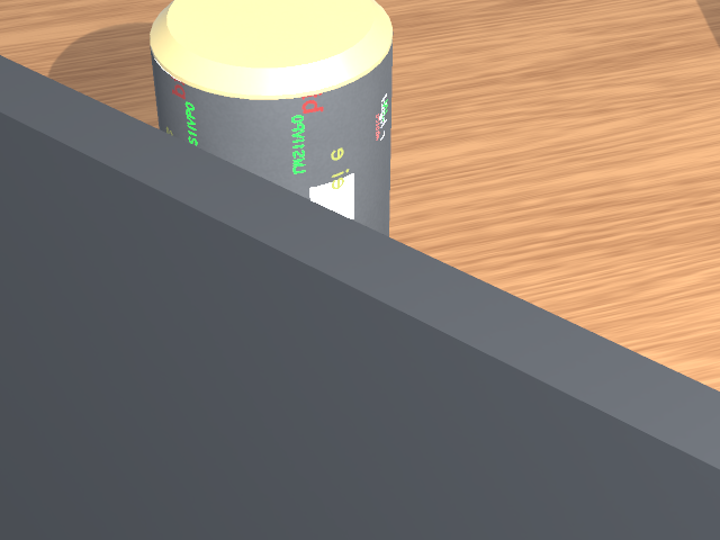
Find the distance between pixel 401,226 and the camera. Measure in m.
around 0.458 metres
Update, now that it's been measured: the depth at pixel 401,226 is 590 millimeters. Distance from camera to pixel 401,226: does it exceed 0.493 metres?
yes
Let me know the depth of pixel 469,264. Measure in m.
around 0.57 metres
